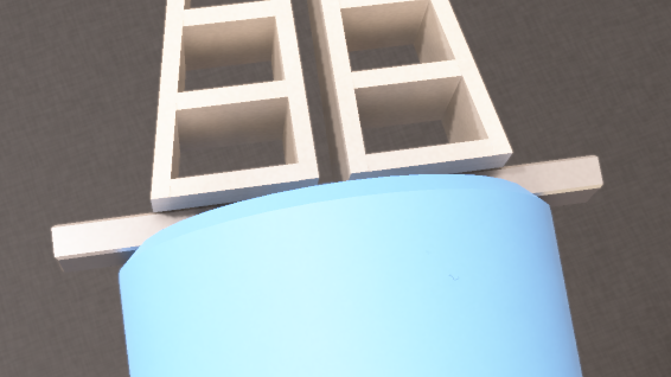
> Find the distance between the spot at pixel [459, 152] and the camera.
25.6 cm
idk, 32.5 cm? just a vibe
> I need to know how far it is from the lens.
25.6 cm
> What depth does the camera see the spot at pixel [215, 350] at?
23 cm
